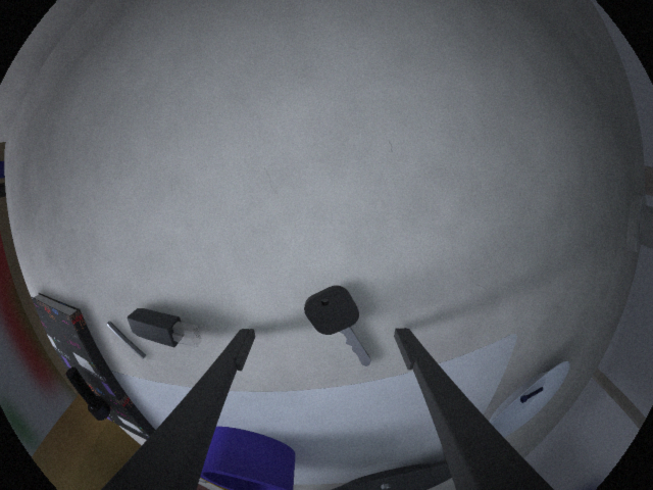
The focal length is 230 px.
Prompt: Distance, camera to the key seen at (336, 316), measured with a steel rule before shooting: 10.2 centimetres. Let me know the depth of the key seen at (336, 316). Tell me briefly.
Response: The answer is 10.2 centimetres.

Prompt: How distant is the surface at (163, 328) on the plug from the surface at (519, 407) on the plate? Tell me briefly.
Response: 36.8 centimetres

